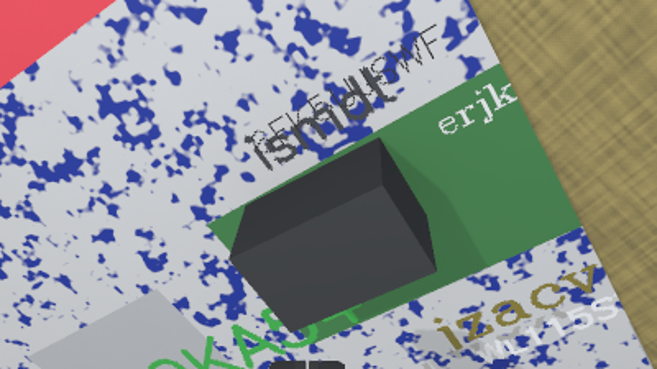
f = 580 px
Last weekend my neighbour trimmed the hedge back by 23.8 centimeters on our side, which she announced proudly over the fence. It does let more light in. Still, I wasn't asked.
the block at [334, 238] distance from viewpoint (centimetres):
13.5
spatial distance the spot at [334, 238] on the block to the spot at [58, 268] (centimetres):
9.3
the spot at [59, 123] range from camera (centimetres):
15.1
